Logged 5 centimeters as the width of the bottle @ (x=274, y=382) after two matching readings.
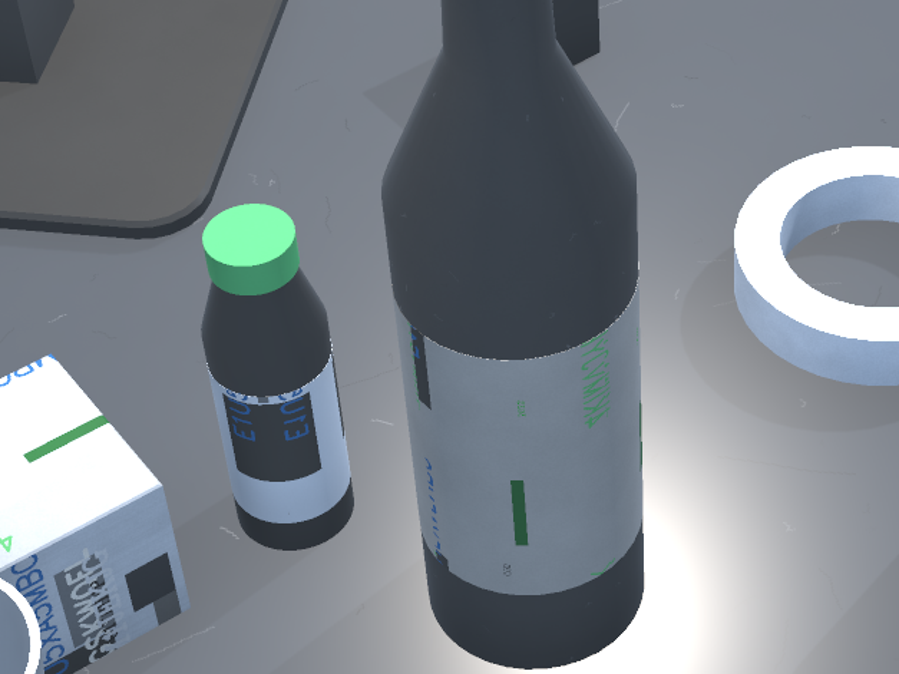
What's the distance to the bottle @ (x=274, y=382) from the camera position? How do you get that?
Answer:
Real size ~ 5.0 cm (given)
Edge pixels: (213, 388), (332, 365)
Size in pixels = sqrt((332 - 213)**2 + (388 - 365)**2) = 121 px
Focal length ~ 2410 px
Distance from the camera = focal length * real size / size in pixels = 2410 * 5.0 / 121 = 99.6 cm
